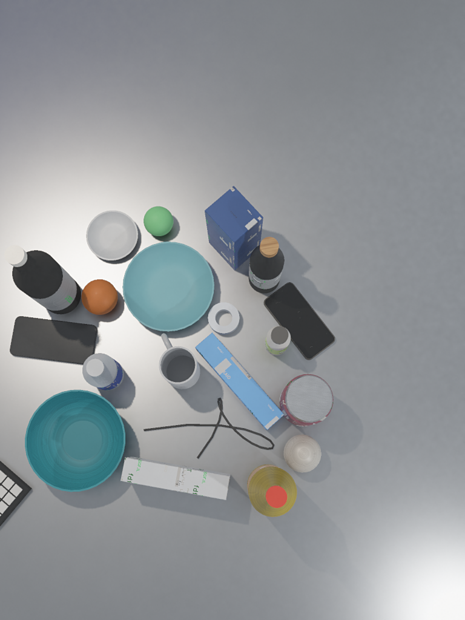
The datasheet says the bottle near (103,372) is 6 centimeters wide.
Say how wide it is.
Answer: Using the given value, 6 centimeters.
